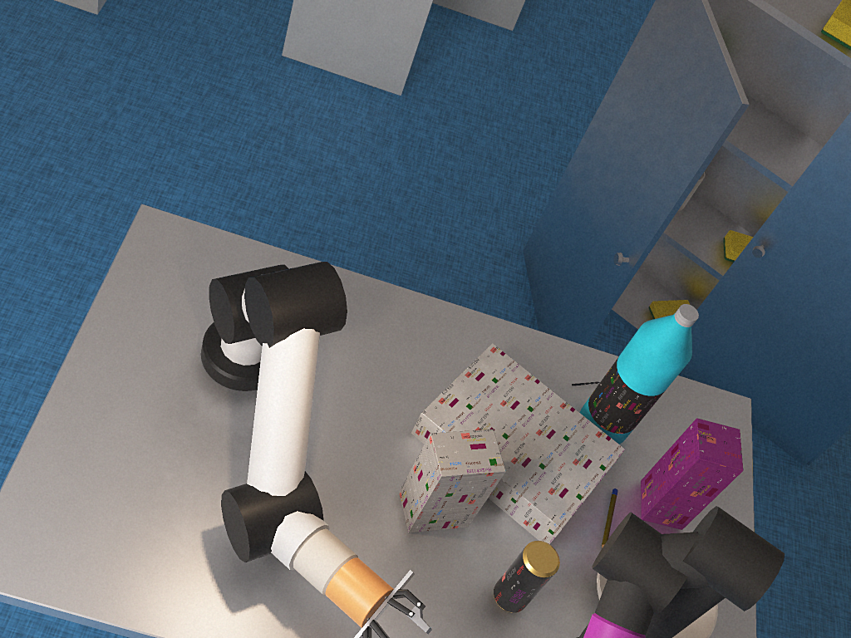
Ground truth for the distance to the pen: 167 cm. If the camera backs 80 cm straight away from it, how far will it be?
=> 247 cm
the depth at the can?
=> 145 cm
